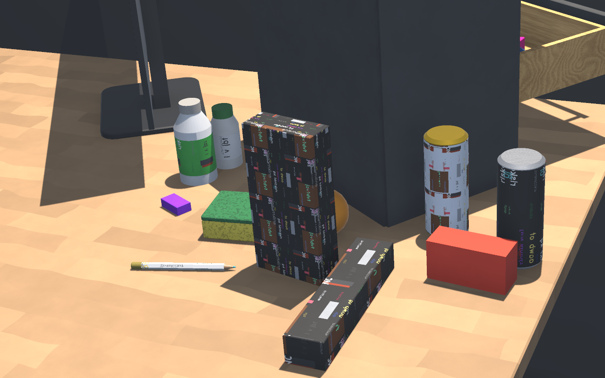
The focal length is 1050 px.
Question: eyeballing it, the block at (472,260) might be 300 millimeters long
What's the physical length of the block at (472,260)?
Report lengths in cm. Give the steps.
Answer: Depth ≈ 118.5 cm
Edge pixels: (426, 251), (516, 269)
Size in pixels = sqrt((516 - 426)^2 + (269 - 251)^2) = 92 px
True size = depth * size in pixels / focal length = 118.5 * 92 / 1050 = 10.4 cm
